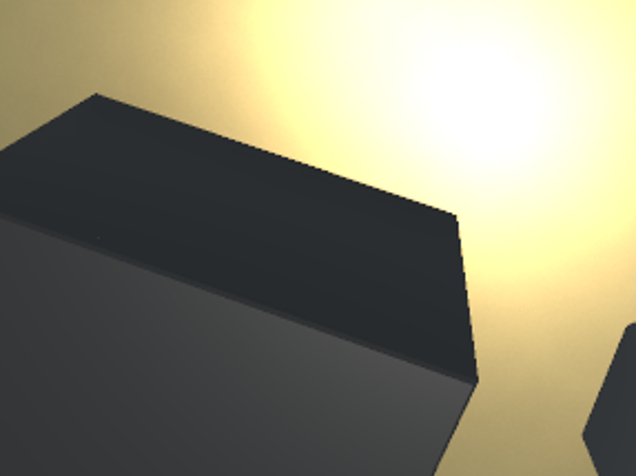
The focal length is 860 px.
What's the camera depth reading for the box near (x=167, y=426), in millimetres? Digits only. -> 171
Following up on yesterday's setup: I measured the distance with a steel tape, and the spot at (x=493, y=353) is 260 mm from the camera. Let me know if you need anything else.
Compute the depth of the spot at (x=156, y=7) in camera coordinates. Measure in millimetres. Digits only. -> 233
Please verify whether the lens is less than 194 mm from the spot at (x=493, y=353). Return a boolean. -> False
